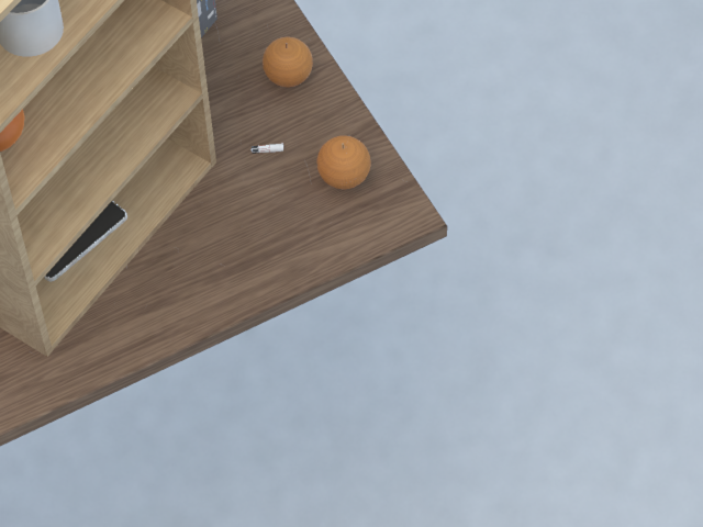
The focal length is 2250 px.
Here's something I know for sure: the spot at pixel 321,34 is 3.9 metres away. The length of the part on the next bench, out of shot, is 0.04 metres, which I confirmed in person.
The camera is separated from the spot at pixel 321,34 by 3.9 metres.
